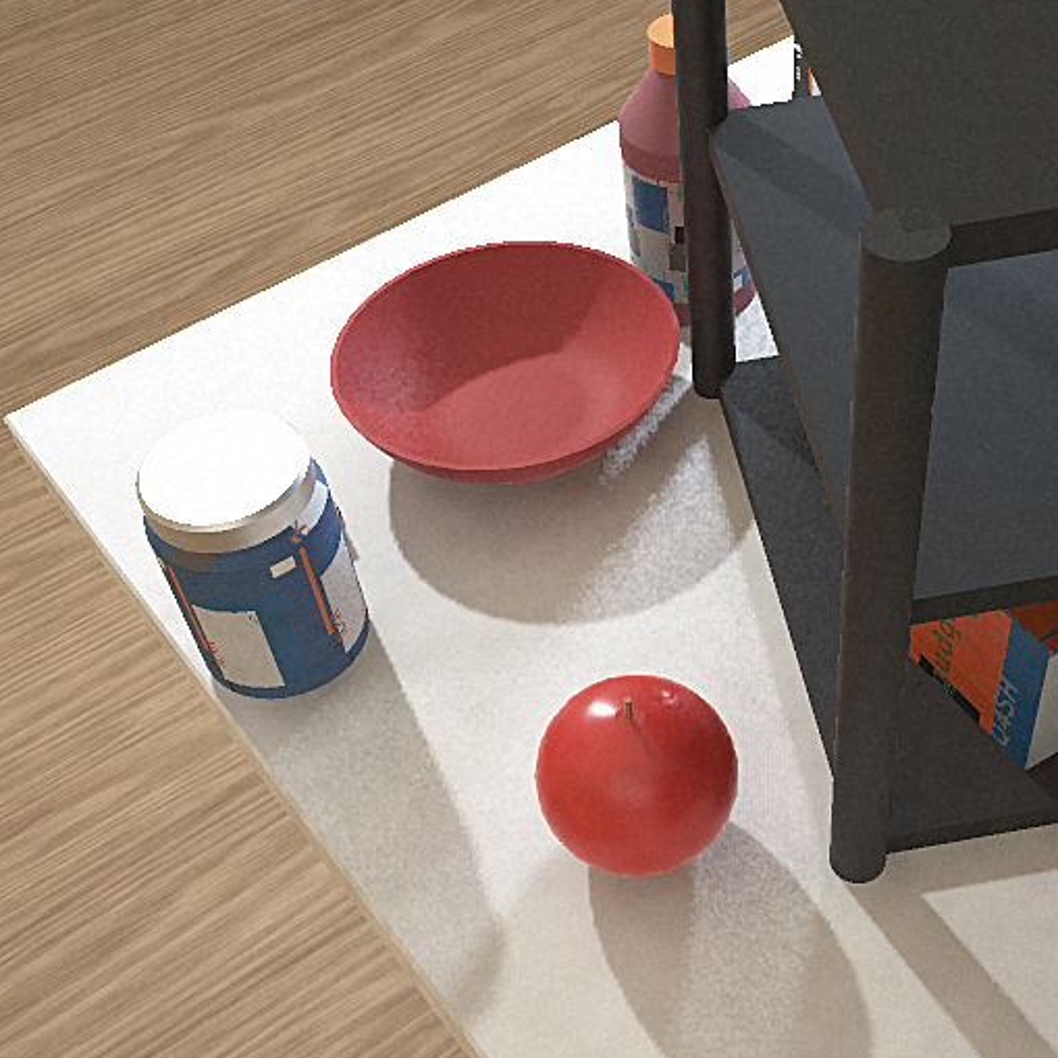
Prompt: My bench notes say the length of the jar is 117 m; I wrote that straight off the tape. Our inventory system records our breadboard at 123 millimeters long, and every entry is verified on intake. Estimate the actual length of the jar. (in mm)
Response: Roughly 117 millimeters. The 117 m figure must have the wrong number or unit.

